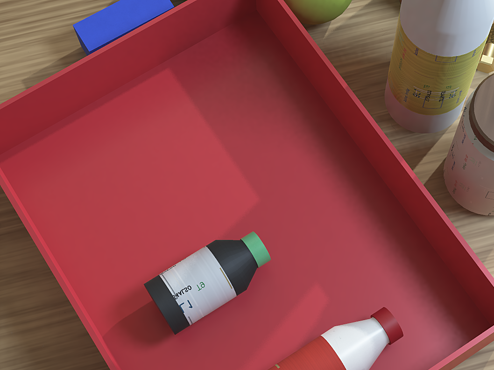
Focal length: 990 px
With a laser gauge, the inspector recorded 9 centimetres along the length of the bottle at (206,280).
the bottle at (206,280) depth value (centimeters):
71
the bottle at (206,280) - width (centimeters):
4.3
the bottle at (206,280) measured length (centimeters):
9
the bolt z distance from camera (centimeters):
81.4
